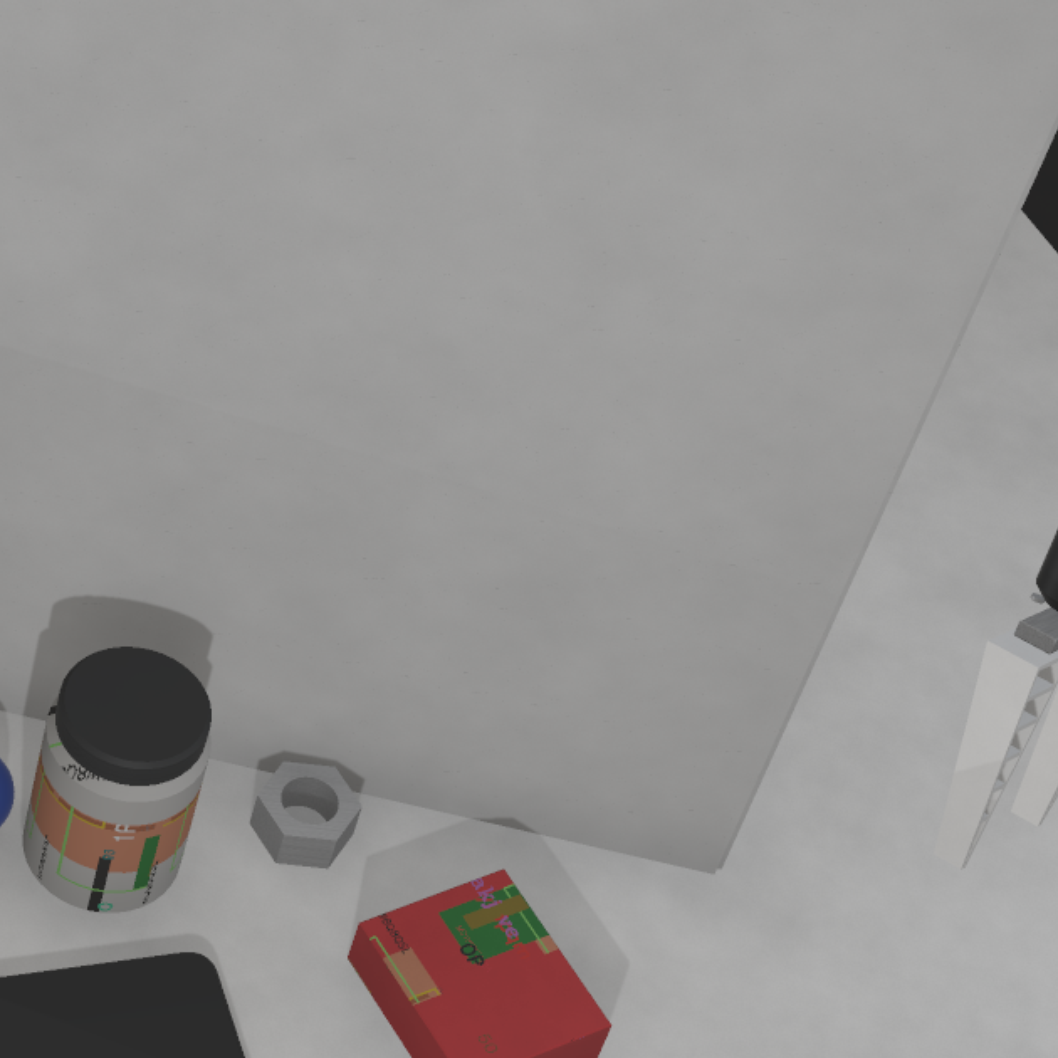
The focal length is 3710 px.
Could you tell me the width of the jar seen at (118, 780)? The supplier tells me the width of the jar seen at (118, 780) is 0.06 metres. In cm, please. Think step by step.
True span ≈ 6.0 cm, as given
There's nothing to calculate: the width is 6.0 cm.
